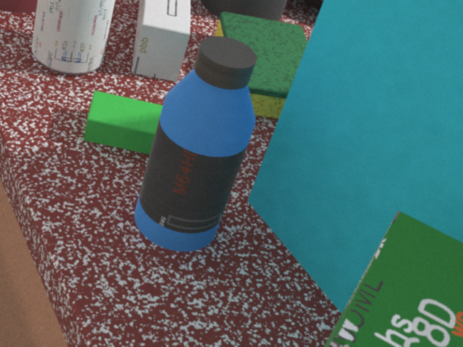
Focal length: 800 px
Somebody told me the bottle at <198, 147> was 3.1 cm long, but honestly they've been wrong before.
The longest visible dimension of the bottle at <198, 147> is 12.6 cm.
